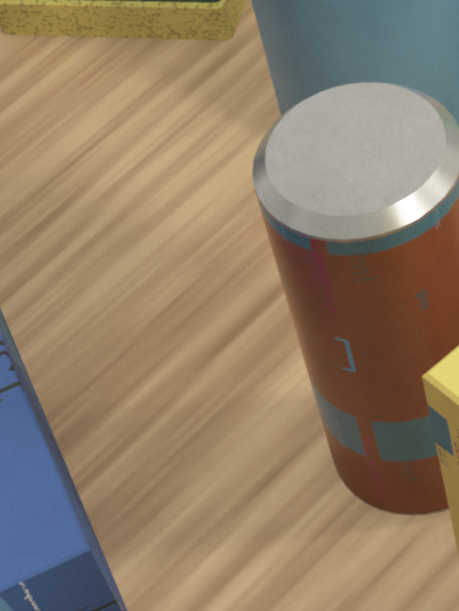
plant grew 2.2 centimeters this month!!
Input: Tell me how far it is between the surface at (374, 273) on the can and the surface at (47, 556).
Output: Roughly 11.3 centimeters.
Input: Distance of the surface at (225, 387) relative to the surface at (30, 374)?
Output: Roughly 6.8 centimeters.
